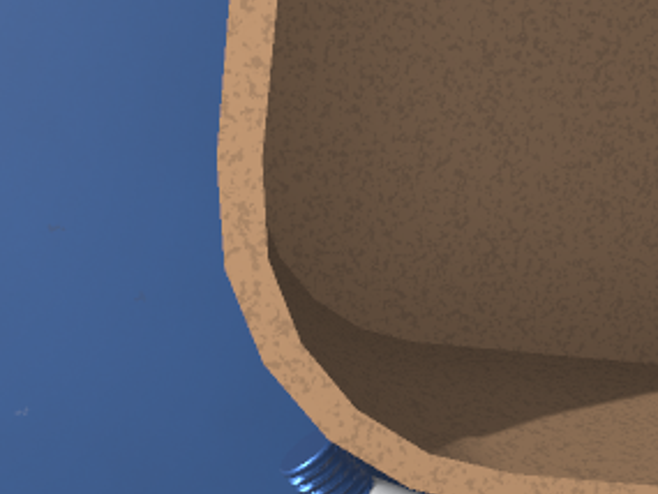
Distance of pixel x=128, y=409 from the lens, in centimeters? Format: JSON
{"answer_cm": 17.9}
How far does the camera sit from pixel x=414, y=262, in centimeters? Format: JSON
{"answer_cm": 17.7}
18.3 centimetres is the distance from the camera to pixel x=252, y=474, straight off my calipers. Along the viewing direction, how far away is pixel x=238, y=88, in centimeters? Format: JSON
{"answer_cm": 10.1}
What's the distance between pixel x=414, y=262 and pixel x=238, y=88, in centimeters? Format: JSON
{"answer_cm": 8.3}
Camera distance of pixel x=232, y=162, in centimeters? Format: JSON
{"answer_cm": 10.2}
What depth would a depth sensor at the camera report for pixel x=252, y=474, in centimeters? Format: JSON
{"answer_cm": 18.3}
